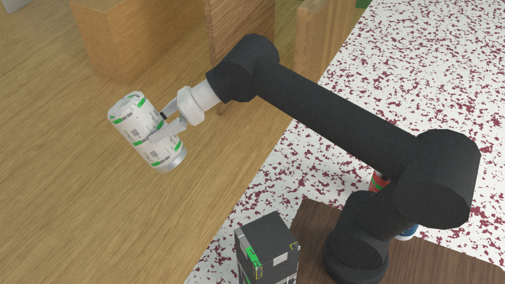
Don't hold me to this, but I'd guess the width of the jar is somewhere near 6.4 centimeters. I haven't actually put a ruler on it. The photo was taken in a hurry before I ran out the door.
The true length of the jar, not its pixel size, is 16 centimeters.
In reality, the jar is 7.5 centimeters wide.
